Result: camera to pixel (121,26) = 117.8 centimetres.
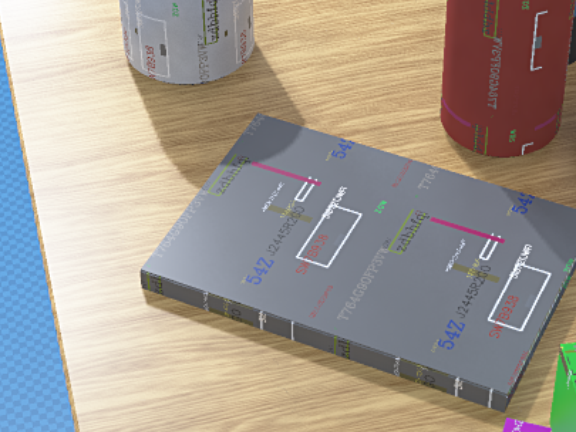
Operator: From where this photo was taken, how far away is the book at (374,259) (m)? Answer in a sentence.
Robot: The camera is separated from the book at (374,259) by 1.028 m.
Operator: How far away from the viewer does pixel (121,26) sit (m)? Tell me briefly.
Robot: The distance between the lens and pixel (121,26) is 1.178 m.
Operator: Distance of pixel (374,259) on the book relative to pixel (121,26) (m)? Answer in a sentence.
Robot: The straight-line distance between pixel (374,259) on the book and pixel (121,26) is 0.27 m.
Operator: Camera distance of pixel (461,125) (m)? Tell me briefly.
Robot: The depth of pixel (461,125) is 1.103 m.
